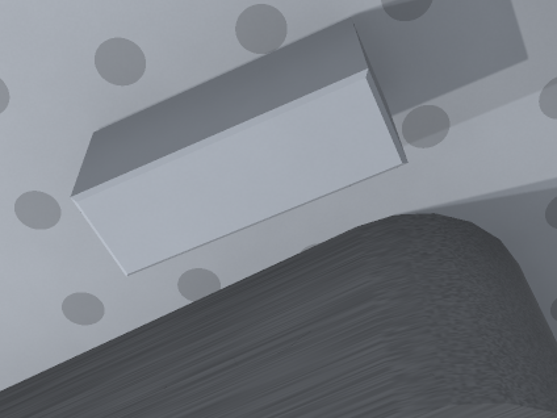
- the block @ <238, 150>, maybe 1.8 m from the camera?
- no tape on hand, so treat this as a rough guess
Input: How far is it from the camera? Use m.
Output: About 0.209 meters
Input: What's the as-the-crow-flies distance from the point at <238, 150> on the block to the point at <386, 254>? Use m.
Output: About 0.071 meters
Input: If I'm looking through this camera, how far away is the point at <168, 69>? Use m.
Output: About 0.241 meters
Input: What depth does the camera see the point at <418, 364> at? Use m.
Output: About 0.213 meters
